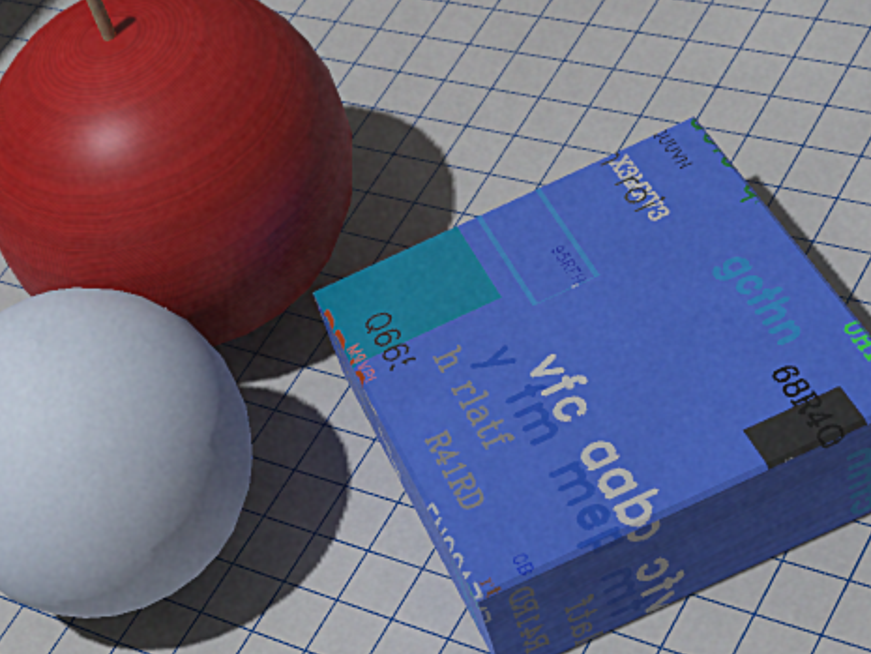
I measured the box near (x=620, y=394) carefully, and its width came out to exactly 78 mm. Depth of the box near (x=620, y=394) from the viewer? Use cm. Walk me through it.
Actual size = 7.8 cm, as given
Edge pixels: (405, 488), (833, 290)
Size in pixels = √((833 - 405)² + (488 - 290)²) = 472 px
Focal length ≈ 2010 px
Depth = focal length · actual size / size in pixels = 2010 · 7.8 / 472 = 33.2 cm
